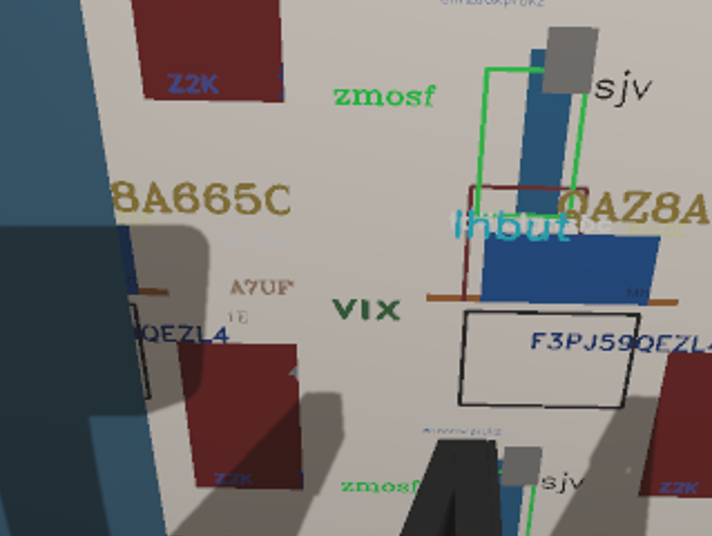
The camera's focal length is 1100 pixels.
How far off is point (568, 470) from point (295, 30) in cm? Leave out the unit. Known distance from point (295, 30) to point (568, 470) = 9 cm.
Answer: 9
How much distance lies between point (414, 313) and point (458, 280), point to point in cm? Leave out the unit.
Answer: 1
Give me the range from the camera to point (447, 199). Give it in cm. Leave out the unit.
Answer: 15
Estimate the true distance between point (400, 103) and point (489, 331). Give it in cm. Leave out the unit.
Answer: 4
